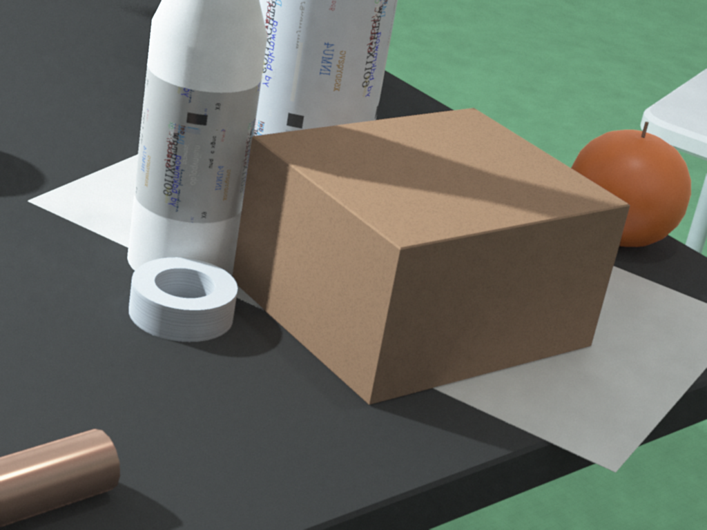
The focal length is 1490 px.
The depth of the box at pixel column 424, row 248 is 70.4 cm.
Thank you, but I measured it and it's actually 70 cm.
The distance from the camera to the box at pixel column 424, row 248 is 70 cm.
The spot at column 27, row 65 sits 104.5 cm from the camera.
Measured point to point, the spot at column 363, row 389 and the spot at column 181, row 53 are 19 cm apart.
